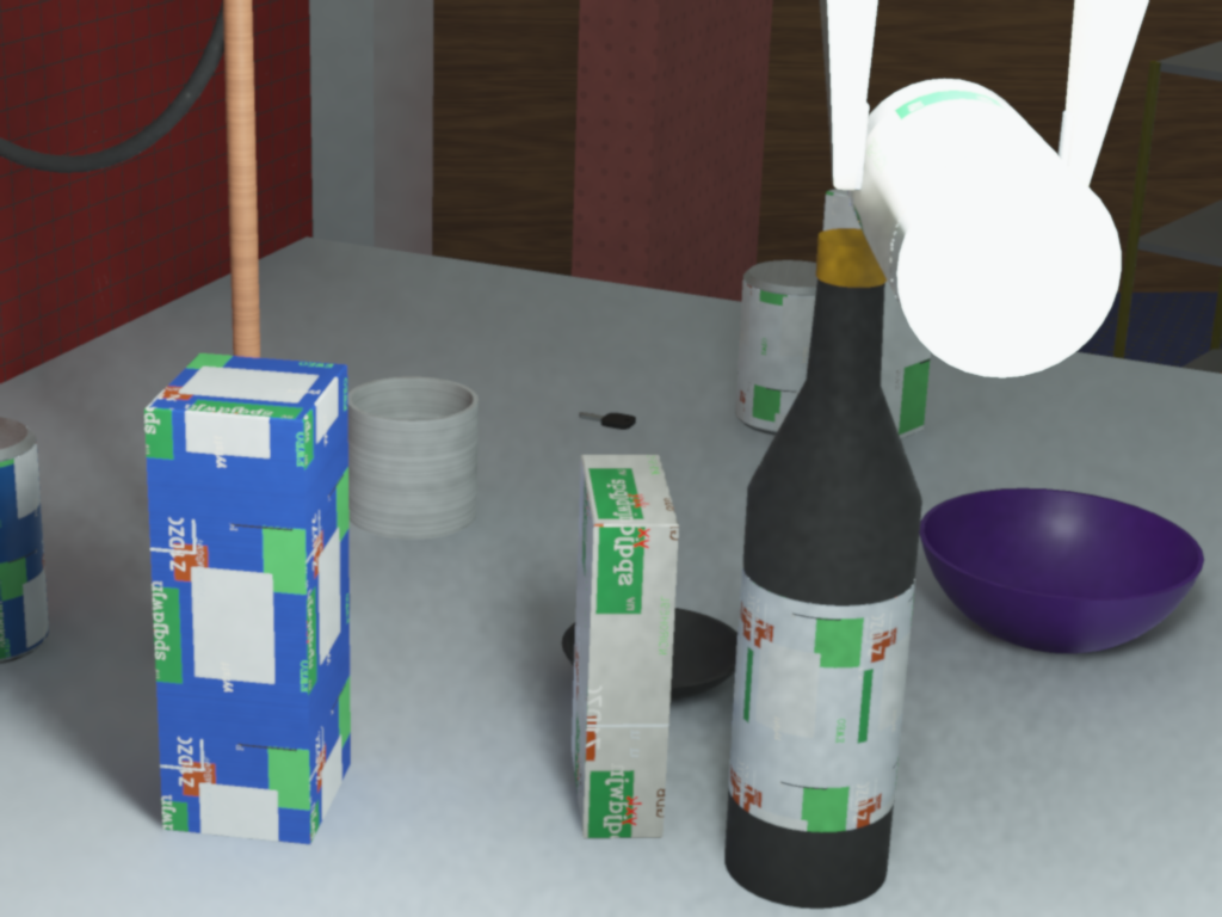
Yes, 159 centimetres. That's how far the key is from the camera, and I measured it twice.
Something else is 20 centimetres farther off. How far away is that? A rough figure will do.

179 centimetres

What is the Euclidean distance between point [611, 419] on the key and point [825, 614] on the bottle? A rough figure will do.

65 centimetres

